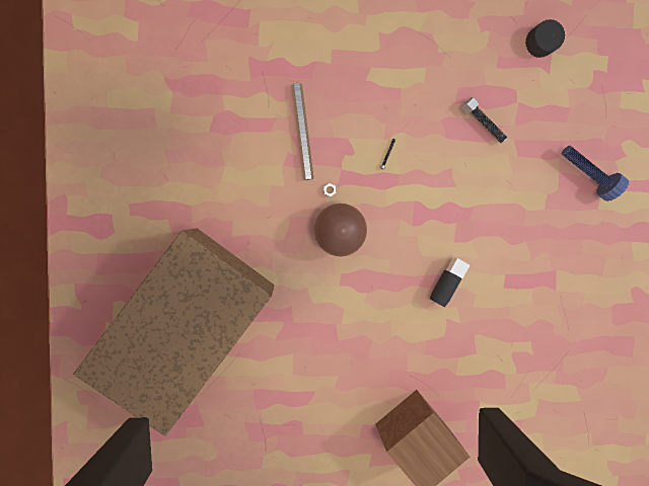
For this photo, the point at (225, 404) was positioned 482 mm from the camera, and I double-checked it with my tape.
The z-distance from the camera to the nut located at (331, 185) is 469 mm.
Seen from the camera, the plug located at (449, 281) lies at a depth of 467 mm.
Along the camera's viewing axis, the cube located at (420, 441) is 438 mm out.
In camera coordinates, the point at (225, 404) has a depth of 482 mm.
